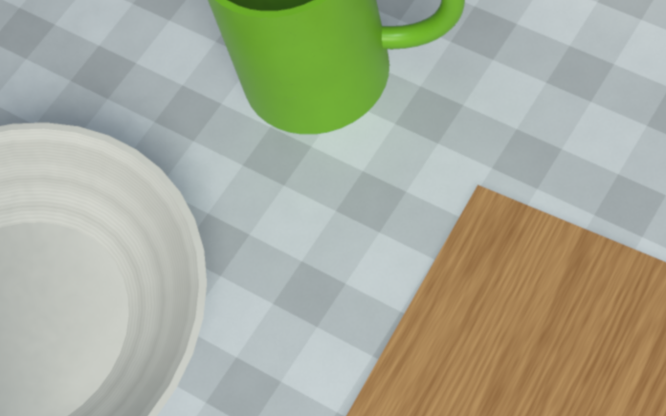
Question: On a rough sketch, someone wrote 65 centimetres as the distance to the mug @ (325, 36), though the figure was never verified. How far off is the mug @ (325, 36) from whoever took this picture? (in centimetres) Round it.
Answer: approx. 55 centimetres

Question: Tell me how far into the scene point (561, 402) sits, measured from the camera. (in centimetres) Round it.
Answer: approx. 53 centimetres

